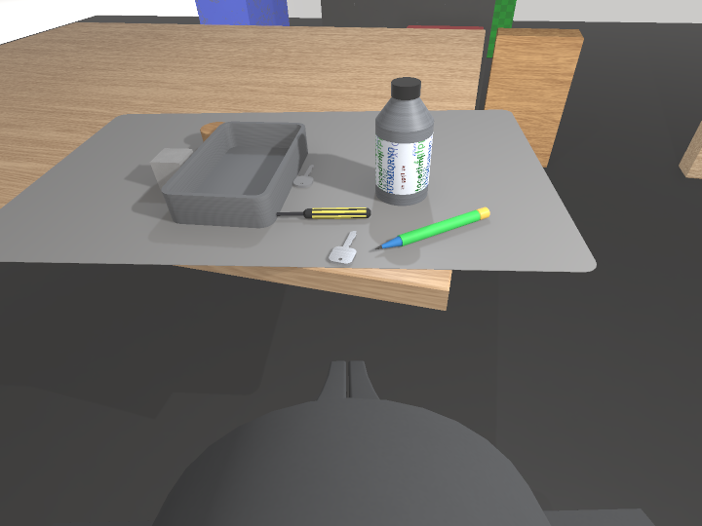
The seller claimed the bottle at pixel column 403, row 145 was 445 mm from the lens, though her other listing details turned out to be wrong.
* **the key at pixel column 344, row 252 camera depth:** 415 mm
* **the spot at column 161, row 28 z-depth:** 1250 mm
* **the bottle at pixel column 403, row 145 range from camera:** 432 mm
